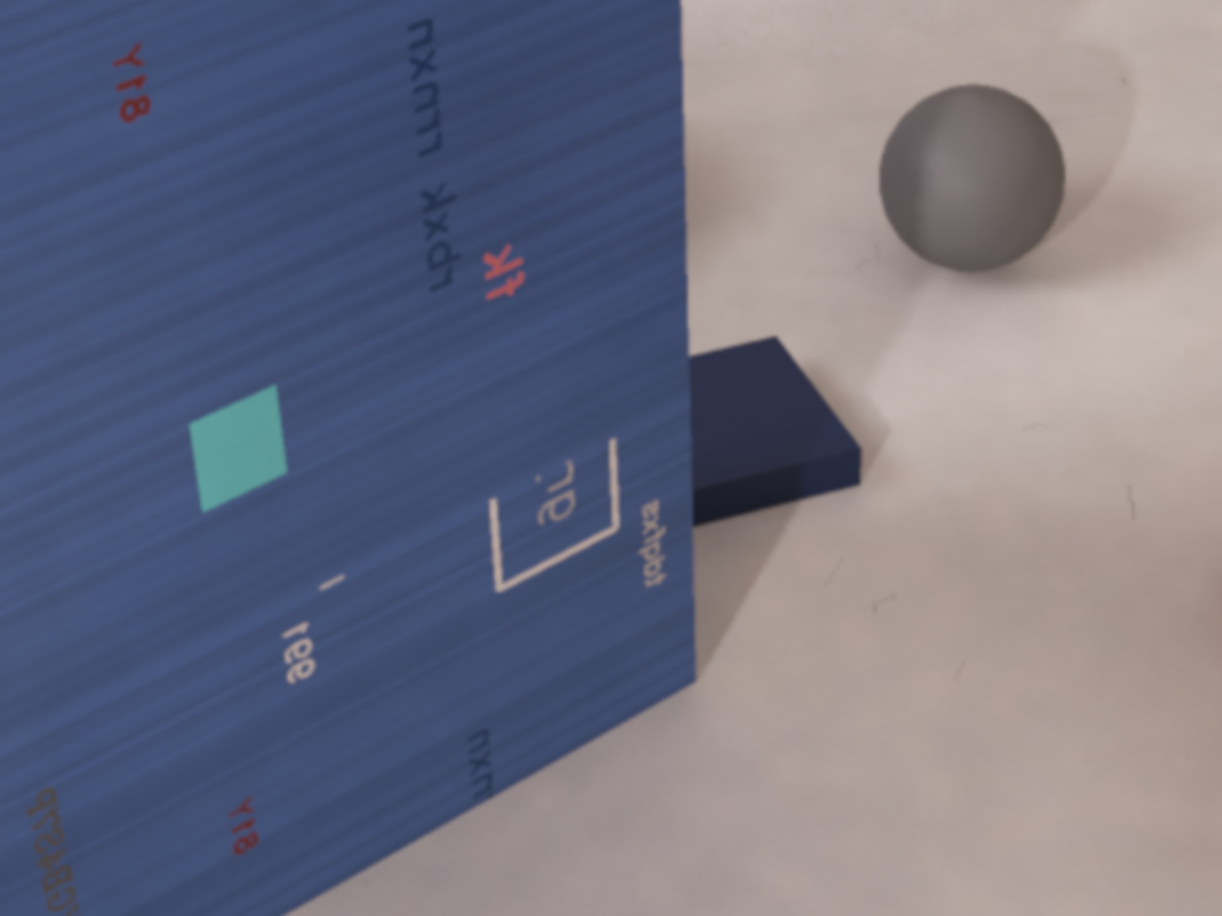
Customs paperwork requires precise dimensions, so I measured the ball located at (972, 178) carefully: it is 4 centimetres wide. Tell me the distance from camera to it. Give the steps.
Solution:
Actual size: about 4.0 cm (your figure)
Edges: (880, 178), (1064, 178)
Size in pixels = 1064 - 880 = 184 px
Focal length: about 2890 px
Depth = focal length * actual size / size in pixels = 2890 * 4.0 / 184 = 62.8 cm
